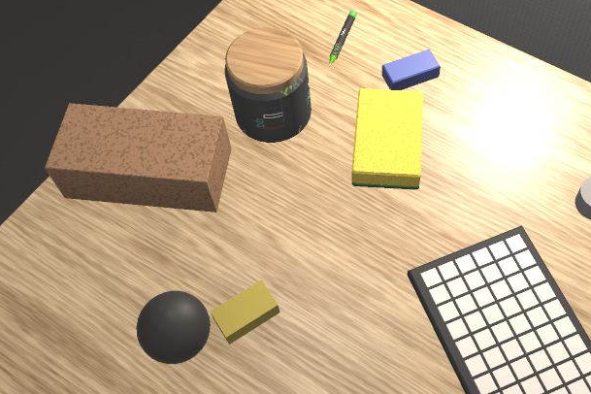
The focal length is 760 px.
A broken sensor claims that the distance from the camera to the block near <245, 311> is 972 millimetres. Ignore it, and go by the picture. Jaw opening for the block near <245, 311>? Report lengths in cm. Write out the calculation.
Depth ≈ 73.2 cm
Edge pixels: (236, 296), (255, 327)
Apparent size = sqrt((255 - 236)^2 + (327 - 296)^2) = 36 px
Real size = depth * apparent size / focal length = 73.2 * 36 / 760 = 3.5 cm
